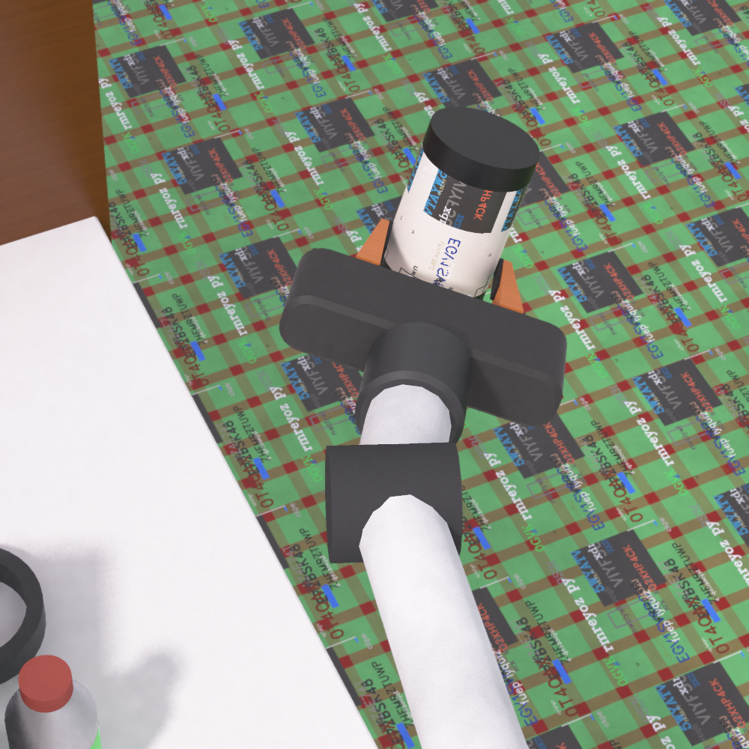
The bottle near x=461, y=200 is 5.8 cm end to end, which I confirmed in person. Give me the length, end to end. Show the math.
Physical span: about 5.8 cm (given)
Answer: 5.8 cm
